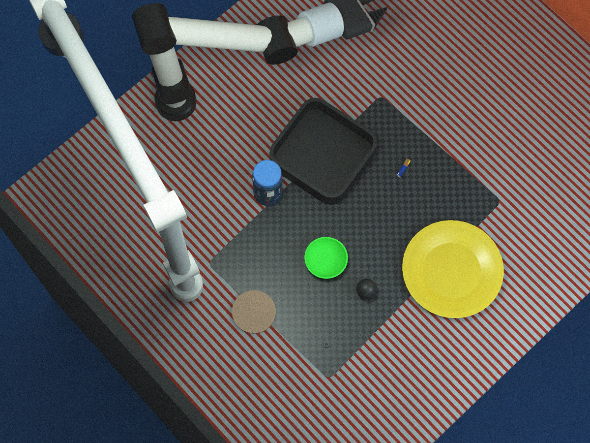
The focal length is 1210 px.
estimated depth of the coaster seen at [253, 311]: 251 centimetres
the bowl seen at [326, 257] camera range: 254 centimetres
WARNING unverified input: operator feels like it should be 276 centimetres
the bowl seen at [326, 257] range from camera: 254 centimetres
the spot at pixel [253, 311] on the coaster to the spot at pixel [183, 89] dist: 48 centimetres
